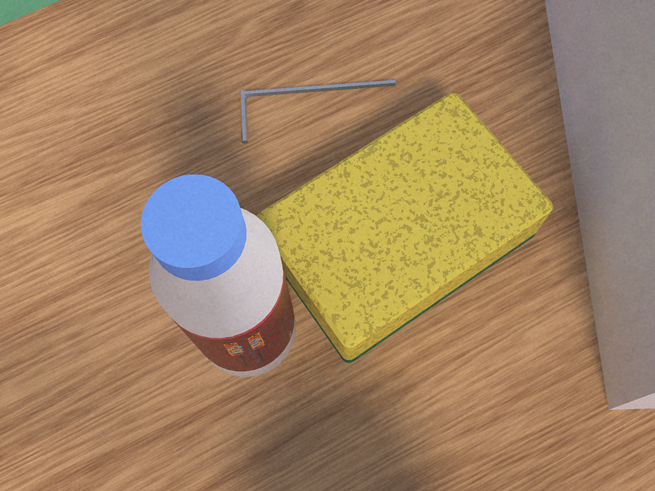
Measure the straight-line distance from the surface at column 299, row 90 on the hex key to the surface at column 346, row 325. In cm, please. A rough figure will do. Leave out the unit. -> 14
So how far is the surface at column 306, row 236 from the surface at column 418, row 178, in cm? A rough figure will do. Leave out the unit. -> 6
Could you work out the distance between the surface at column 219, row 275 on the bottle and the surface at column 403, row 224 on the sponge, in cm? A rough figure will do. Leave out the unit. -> 12
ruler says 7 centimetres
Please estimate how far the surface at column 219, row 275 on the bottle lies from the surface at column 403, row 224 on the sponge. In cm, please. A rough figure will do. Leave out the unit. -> 7
